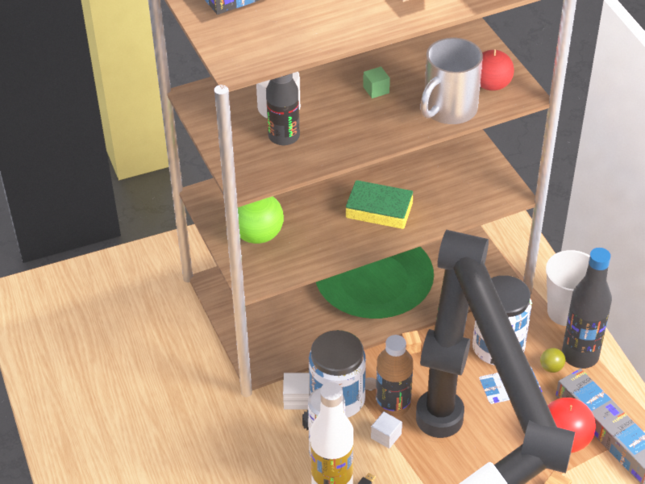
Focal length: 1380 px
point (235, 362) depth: 2.18 m
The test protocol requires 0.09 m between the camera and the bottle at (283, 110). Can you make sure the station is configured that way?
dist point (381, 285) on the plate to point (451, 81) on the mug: 0.49 m
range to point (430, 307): 2.25 m
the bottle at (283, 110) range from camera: 1.88 m
